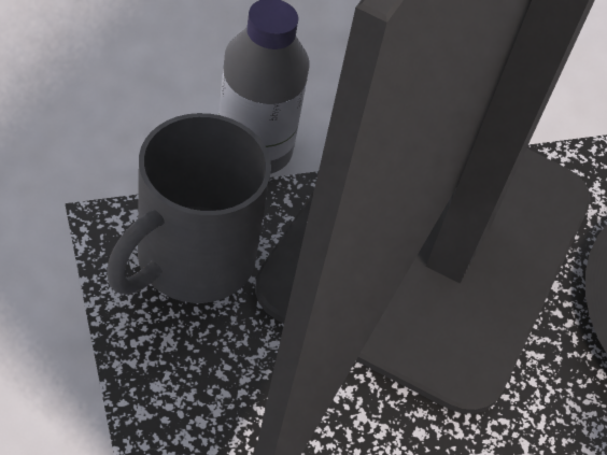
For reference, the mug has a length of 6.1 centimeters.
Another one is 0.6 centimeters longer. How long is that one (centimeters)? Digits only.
6.7

